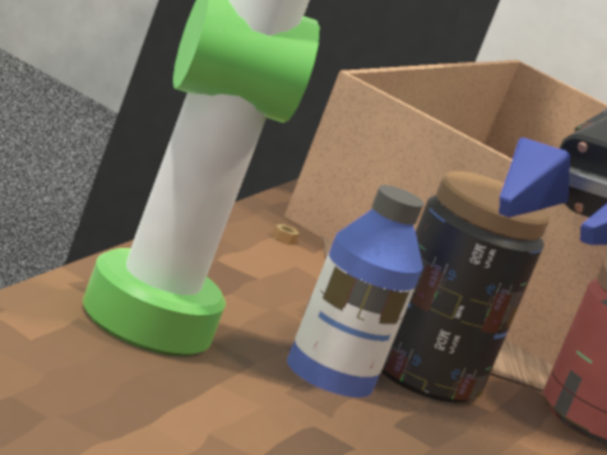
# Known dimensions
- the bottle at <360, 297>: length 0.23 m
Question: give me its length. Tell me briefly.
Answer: From what you told me, 0.23 m.

